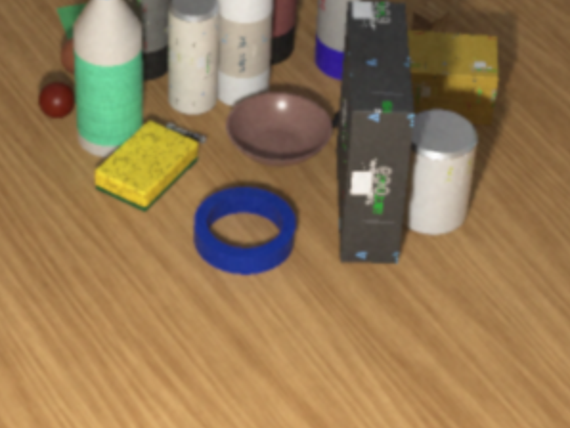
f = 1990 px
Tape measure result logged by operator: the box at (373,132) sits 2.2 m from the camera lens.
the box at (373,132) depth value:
2.2 m
